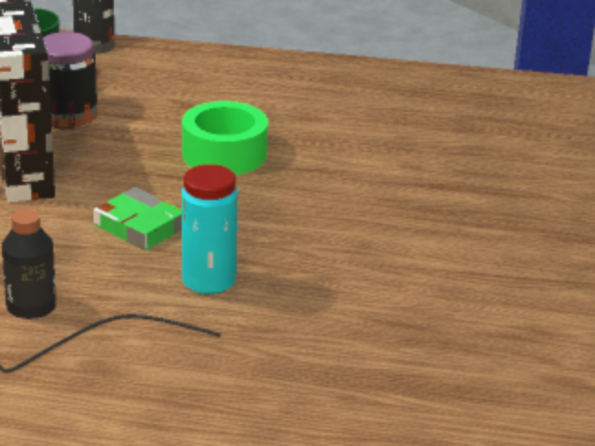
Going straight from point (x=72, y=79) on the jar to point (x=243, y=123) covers 0.2 m.
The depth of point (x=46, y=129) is 1.9 m.
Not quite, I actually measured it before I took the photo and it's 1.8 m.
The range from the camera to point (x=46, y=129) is 1.8 m.
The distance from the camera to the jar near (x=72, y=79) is 2 m.
